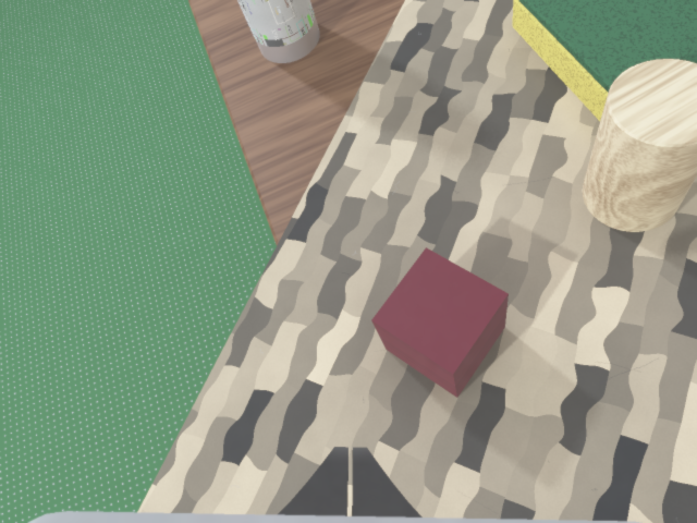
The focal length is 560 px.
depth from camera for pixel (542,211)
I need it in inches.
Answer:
11.9
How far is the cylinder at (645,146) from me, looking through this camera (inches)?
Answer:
9.1
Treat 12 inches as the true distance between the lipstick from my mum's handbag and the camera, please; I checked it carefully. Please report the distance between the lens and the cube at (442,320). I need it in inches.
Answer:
9.5
